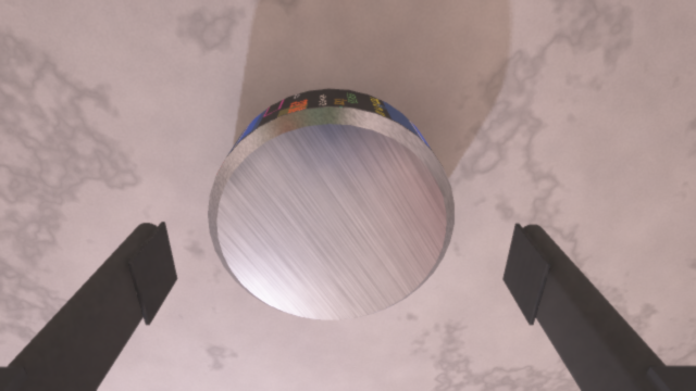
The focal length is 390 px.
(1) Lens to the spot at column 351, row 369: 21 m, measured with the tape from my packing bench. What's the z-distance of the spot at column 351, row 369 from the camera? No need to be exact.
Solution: About 21 cm, going by the photo. Is 21 m a typo?
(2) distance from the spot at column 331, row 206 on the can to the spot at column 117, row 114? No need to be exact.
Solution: 9 cm.
